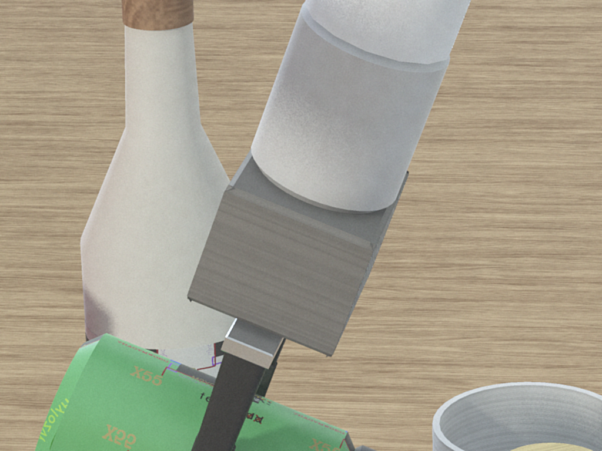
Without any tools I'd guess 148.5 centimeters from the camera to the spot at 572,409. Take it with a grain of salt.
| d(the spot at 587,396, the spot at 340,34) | 35.5 centimeters |
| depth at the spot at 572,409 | 120.2 centimeters |
